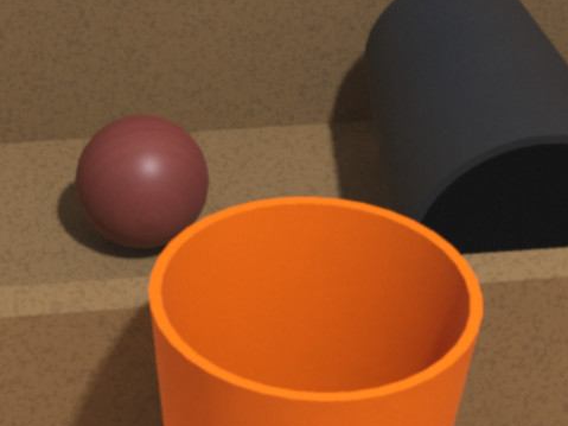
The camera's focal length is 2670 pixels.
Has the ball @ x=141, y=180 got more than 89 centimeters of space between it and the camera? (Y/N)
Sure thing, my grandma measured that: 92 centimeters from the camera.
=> Y.
